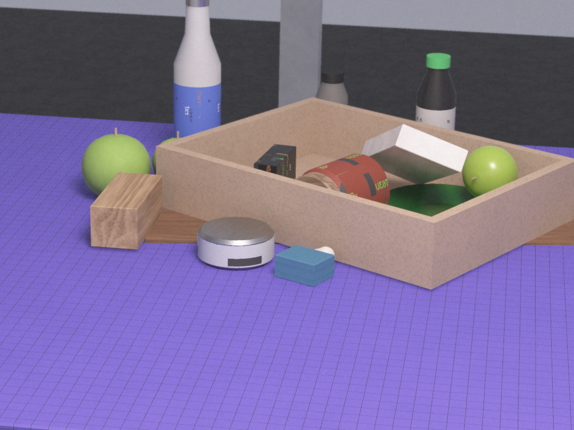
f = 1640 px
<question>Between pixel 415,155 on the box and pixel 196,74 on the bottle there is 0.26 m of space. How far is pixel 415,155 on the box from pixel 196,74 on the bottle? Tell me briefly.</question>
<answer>I'll go with the given 0.26 m.</answer>
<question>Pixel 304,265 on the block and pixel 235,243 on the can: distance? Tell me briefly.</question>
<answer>Straight line: 0.06 m.</answer>
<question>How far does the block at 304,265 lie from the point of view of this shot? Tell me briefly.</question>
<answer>That's 1.33 m.</answer>
